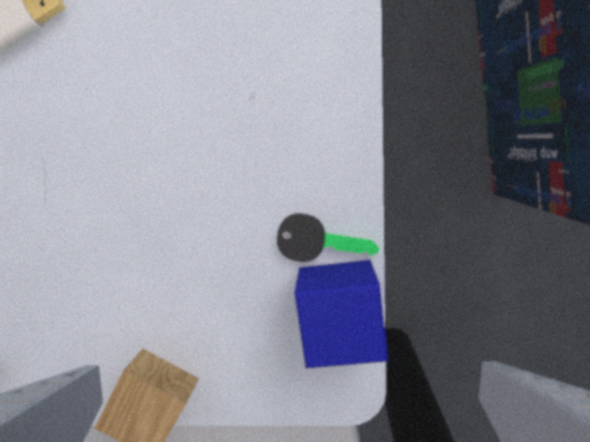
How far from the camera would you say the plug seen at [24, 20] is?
14.5 cm
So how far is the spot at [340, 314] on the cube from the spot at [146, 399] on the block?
9.4 cm
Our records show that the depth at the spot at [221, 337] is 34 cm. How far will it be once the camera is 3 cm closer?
31 cm
